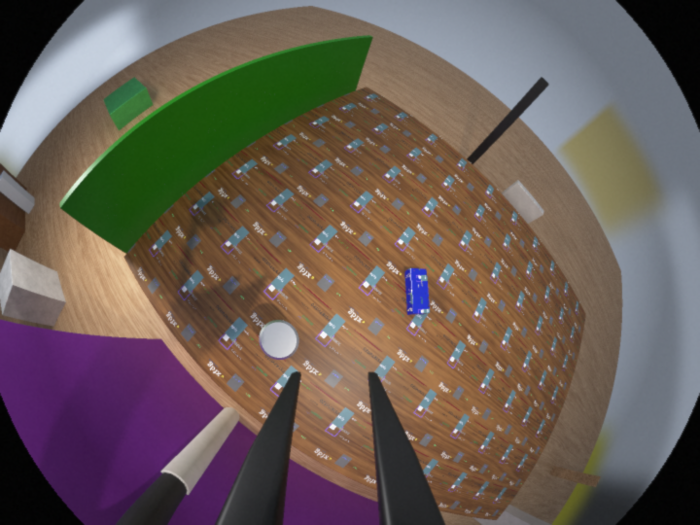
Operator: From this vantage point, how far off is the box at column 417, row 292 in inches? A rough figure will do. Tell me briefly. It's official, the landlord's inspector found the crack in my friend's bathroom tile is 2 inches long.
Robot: Maybe 21 inches.
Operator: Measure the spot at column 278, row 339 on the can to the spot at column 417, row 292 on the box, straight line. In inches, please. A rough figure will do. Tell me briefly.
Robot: Just about 13 inches.
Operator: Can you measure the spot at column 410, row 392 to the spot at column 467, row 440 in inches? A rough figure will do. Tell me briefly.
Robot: 11 inches or so.
